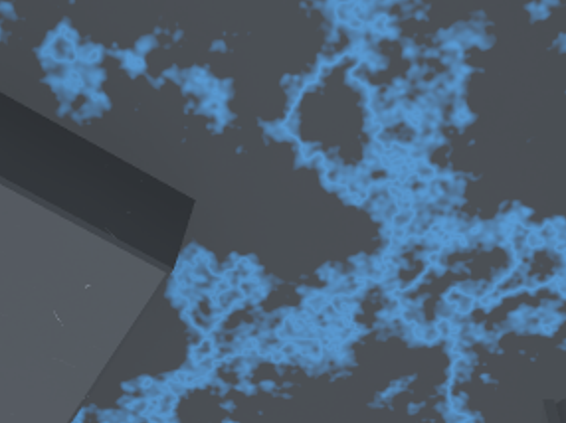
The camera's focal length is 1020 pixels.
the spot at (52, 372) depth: 7.1 inches
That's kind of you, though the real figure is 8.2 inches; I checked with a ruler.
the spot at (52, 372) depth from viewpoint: 8.2 inches
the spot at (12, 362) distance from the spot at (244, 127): 2.6 inches
